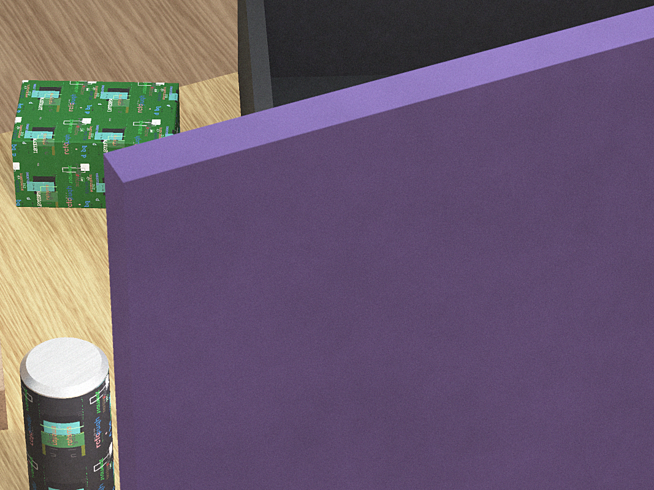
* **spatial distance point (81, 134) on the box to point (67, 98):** 5 cm
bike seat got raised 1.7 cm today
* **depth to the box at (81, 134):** 171 cm
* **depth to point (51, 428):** 141 cm
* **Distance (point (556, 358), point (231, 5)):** 223 cm
